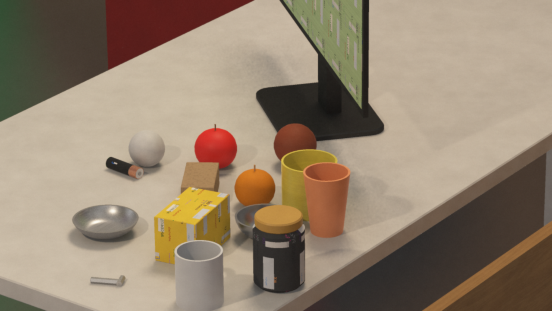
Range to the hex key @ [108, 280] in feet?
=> Approx. 11.2 ft.
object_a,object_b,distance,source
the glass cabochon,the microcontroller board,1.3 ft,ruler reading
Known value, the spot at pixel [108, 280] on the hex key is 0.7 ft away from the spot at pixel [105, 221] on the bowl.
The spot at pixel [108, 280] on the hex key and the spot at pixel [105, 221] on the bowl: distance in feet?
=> 0.7 ft.
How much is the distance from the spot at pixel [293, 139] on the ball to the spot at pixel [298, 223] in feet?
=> Approx. 1.4 ft.
